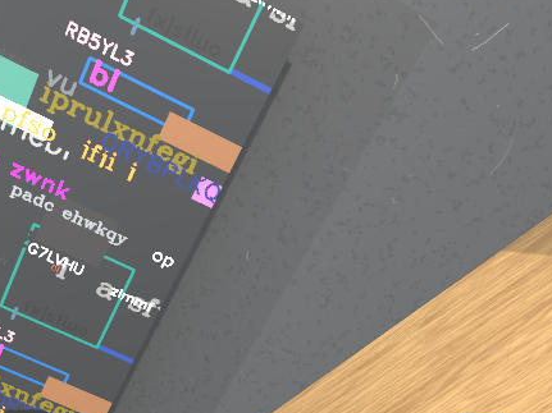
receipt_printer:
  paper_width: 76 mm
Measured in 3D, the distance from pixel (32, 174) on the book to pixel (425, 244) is 177 mm.
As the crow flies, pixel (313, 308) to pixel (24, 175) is 144 mm.
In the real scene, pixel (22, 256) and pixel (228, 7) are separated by 136 mm, point to point.
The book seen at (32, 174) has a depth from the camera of 219 mm.
